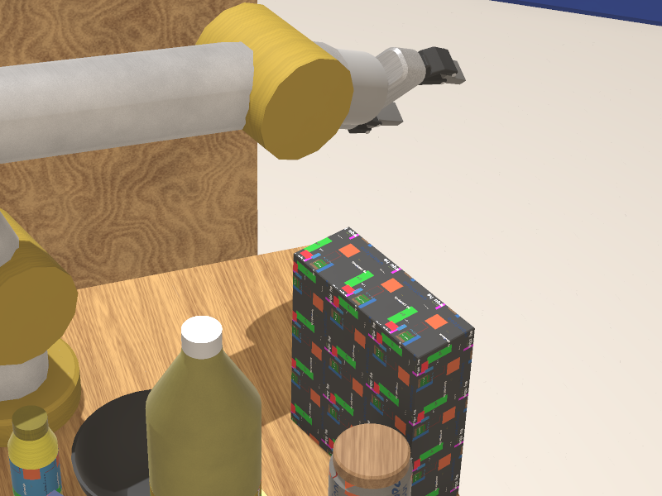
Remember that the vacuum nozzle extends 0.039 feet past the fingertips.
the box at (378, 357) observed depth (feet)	5.1
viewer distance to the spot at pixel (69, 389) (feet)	5.6
